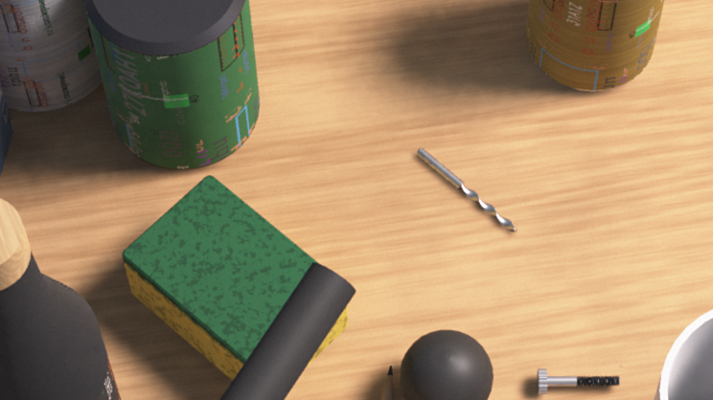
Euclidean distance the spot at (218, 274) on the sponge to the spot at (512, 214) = 15.3 centimeters.
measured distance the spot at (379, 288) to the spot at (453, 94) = 11.6 centimeters.
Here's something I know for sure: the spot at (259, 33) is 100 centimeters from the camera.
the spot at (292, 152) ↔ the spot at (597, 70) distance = 15.6 centimeters.
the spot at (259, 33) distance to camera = 100 centimeters.
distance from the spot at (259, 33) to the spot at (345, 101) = 6 centimeters.
